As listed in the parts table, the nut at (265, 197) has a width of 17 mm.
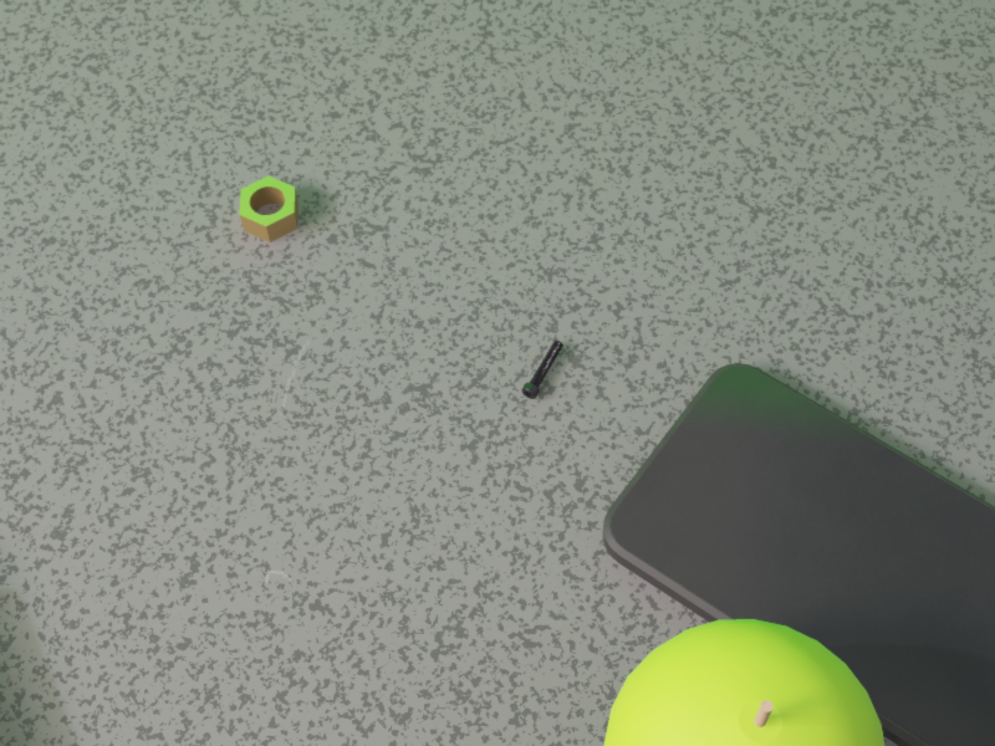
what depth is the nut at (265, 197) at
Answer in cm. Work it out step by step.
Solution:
Actual size ≈ 1.7 cm, as given
Opposite edges: (240, 209), (297, 209)
Apparent size = 297 - 240 = 57 px
Focal length ≈ 1530 px
Depth = focal length · actual size / apparent size = 1530 · 1.7 / 57 = 45.6 cm
